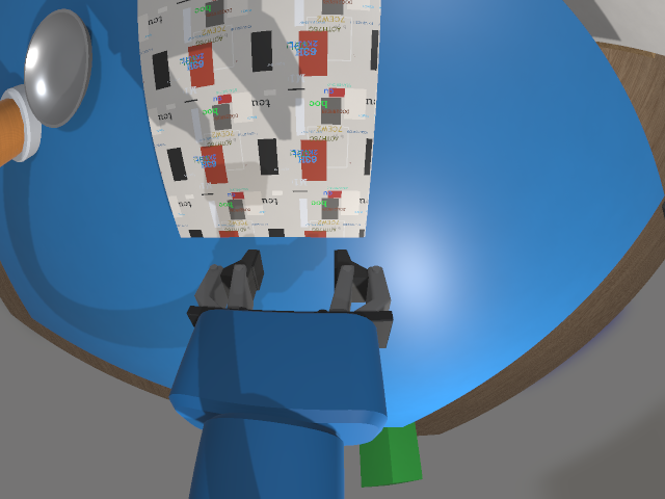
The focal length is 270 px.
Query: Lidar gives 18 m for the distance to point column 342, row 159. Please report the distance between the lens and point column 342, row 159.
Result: Roughly 18 centimeters. The 18 m figure must have the wrong number or unit.
